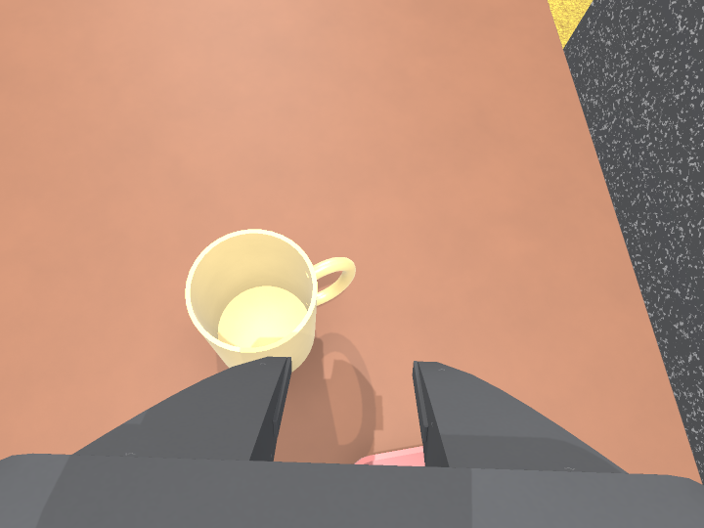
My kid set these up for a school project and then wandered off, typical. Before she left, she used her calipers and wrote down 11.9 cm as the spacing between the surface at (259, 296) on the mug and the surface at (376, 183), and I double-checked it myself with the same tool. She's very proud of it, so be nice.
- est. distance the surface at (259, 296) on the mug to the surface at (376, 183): 11.9 cm
